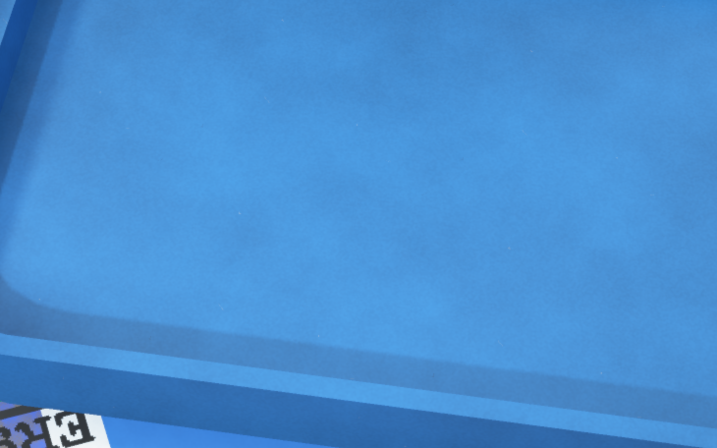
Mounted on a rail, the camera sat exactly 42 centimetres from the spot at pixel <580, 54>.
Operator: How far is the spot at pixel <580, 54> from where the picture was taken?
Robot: 42 centimetres
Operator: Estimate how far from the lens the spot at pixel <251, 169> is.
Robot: 39.7 centimetres
